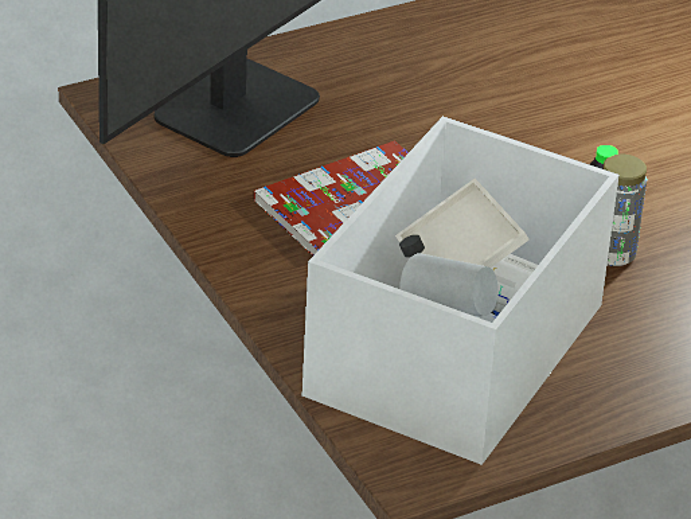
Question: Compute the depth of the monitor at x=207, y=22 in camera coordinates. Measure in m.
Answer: 3.68 m

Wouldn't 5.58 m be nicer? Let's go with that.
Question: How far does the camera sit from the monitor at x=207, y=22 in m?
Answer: 3.68 m

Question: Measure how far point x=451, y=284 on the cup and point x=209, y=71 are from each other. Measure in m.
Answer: 0.74 m

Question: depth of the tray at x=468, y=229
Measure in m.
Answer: 3.32 m

